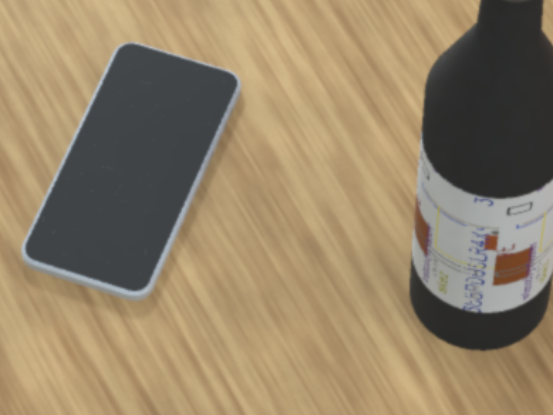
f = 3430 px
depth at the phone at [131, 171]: 6 ft
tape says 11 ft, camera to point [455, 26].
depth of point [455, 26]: 11 ft
